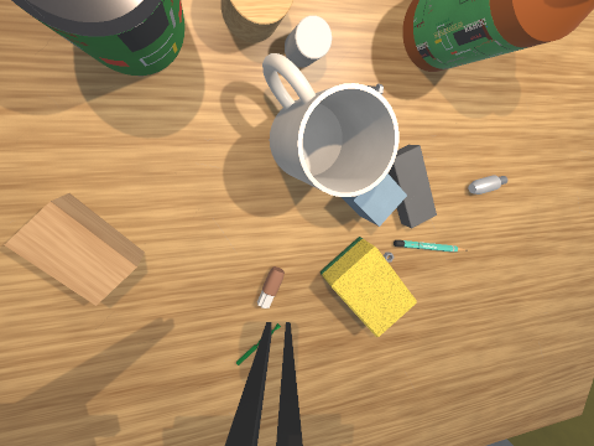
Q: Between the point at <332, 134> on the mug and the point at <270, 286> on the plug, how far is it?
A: 6 in
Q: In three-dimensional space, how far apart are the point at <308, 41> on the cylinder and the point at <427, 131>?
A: 6.1 in
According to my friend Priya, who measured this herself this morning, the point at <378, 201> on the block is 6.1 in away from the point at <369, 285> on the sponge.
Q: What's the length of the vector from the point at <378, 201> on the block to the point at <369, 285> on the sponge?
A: 6.1 in
